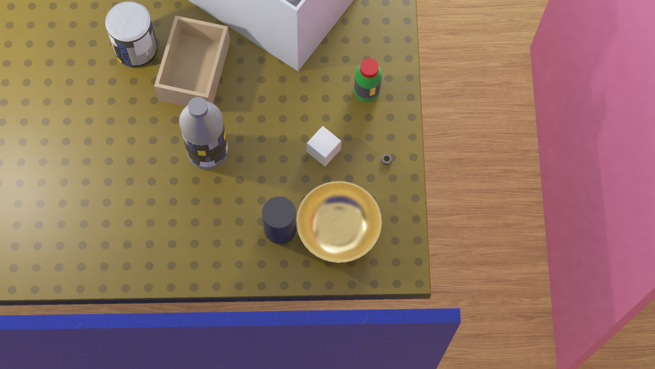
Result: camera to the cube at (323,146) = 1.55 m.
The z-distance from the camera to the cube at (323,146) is 1.55 m.
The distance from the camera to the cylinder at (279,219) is 1.48 m.
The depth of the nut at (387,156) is 1.58 m.
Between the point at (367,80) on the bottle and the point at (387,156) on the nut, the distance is 0.1 m.
